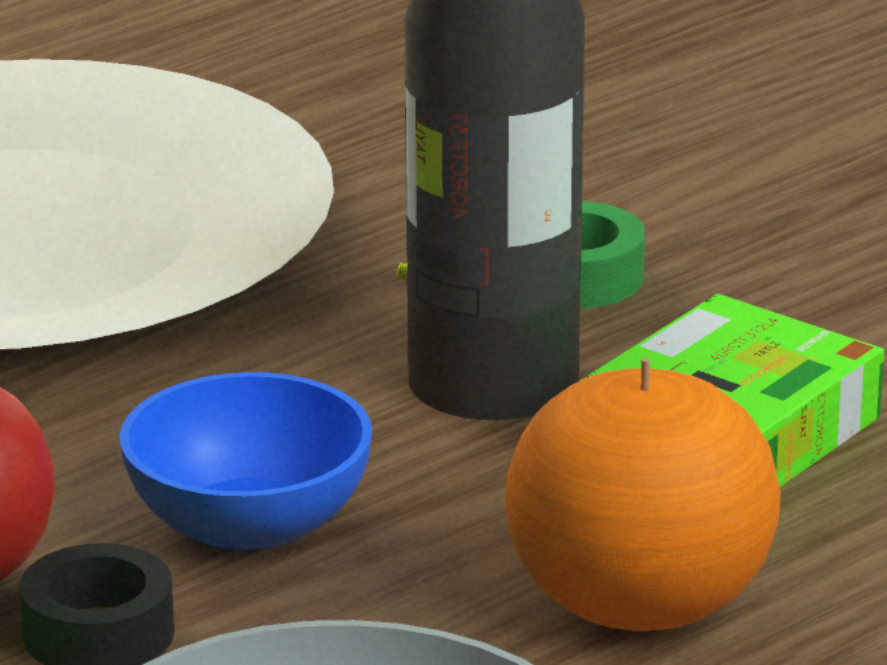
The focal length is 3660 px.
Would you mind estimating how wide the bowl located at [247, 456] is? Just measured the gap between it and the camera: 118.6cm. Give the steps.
Distance from the camera = 118.6 cm (your figure)
Edge pixels: (124, 461), (366, 461)
Span in pixels = 366 - 124 = 242 px
Actual span = distance from the camera × span in pixels / focal length = 118.6 × 242 / 3660 = 7.8 cm
